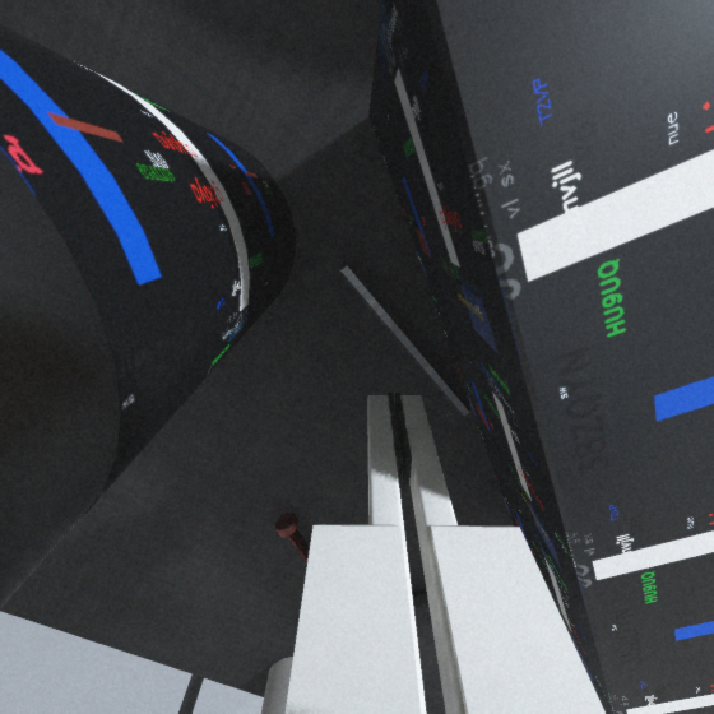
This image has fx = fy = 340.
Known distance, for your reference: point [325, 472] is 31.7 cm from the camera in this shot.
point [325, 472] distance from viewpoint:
31.7 cm
